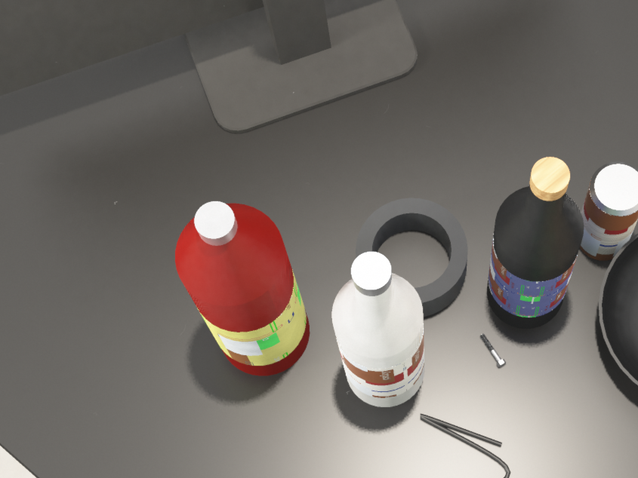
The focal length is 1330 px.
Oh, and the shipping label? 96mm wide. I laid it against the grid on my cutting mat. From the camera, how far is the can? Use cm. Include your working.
Actual size ≈ 5.1 cm
Opposite edges: (584, 200), (636, 221)
Size in the image = sqrt((636 - 584)^2 + (221 - 200)^2) = 56 px
Distance = focal length * actual size / size in the image = 1330 * 5.1 / 56 = 121.1 cm
